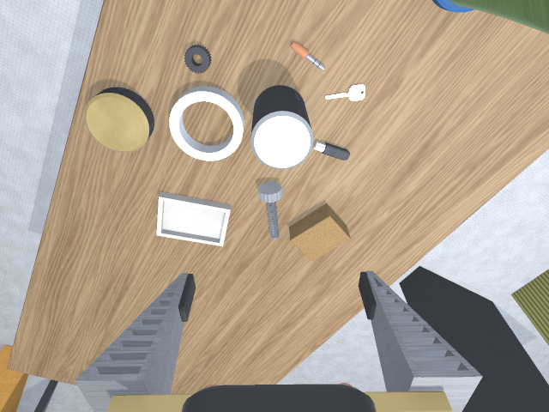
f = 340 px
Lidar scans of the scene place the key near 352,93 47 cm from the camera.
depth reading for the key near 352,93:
47 cm
